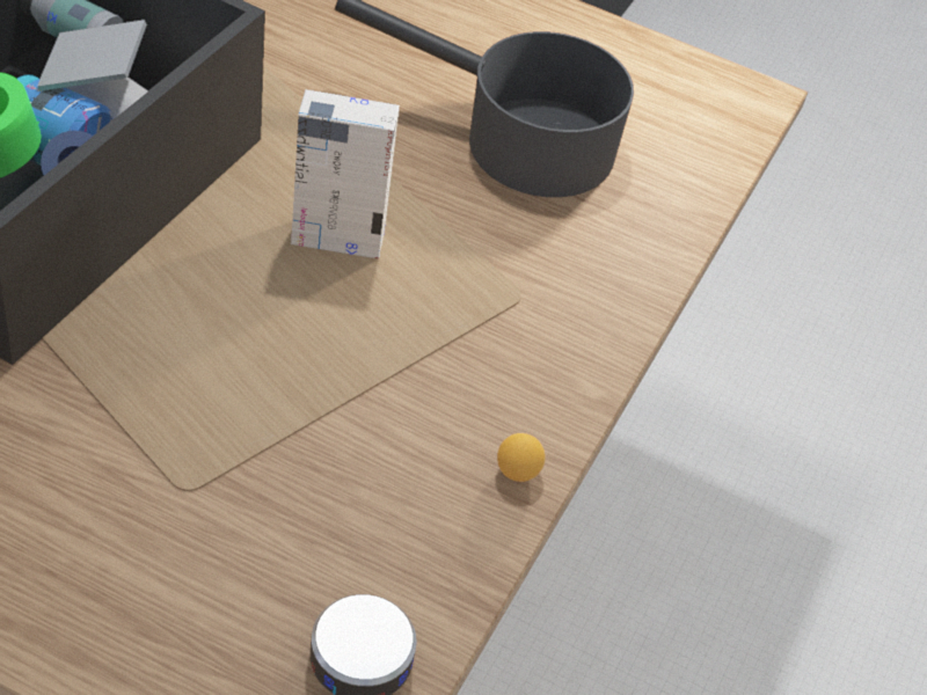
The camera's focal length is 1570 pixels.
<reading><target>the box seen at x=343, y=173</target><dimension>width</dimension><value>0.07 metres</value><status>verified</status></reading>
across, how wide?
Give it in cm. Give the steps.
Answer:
Actual size = 7.0 cm (from the question)
There's nothing to calculate: the width is 7.0 cm.
